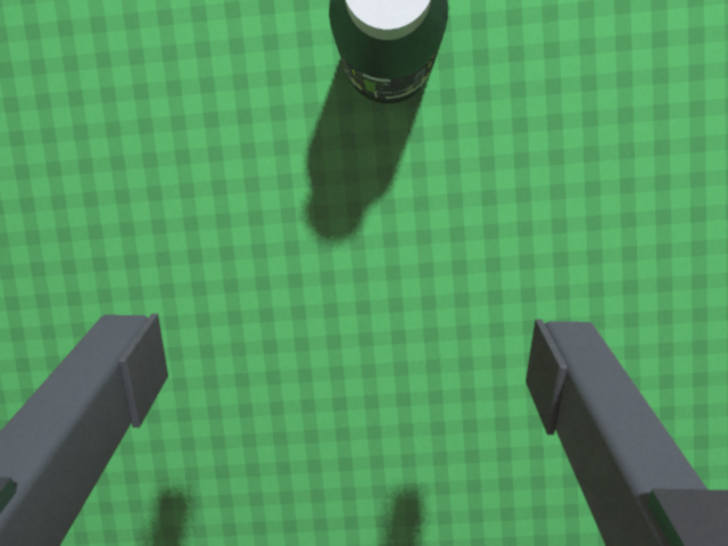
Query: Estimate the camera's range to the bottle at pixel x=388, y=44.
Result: 20.3cm.
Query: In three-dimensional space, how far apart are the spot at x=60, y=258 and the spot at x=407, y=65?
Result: 21.4cm.
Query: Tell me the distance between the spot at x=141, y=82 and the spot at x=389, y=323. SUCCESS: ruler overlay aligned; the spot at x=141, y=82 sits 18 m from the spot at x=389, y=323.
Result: Roughly 18cm. The 18 m figure must have the wrong number or unit.
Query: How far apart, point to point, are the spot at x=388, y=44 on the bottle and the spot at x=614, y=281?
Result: 17.5cm.
